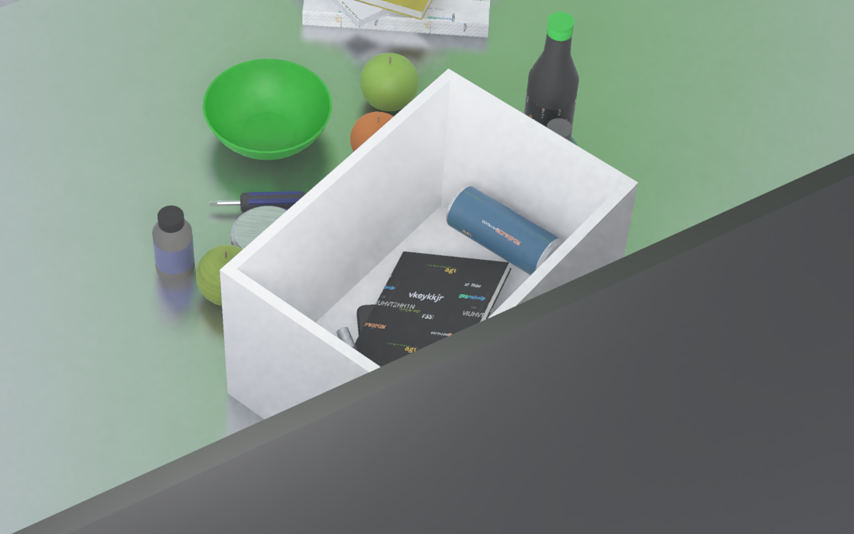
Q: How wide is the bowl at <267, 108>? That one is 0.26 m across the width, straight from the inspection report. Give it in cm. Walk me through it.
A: Actual size = 26.0 cm (as stated)
So the width is 26.0 cm.
